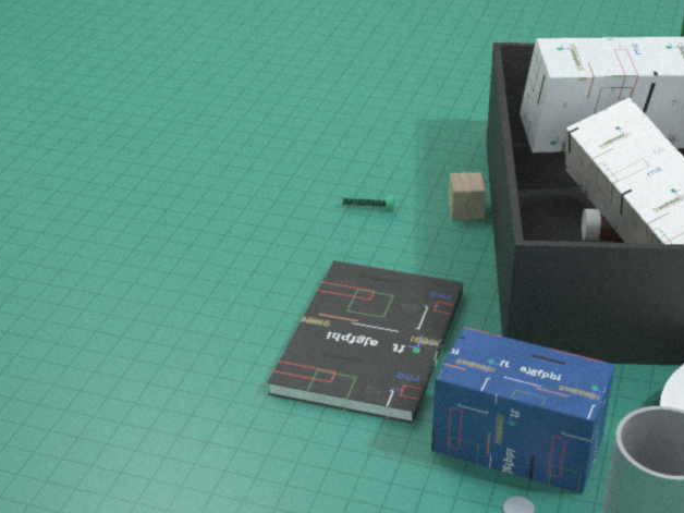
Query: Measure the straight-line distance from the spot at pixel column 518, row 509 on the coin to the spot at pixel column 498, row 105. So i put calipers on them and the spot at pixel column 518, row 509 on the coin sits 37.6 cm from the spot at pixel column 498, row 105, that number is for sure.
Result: 37.6 cm
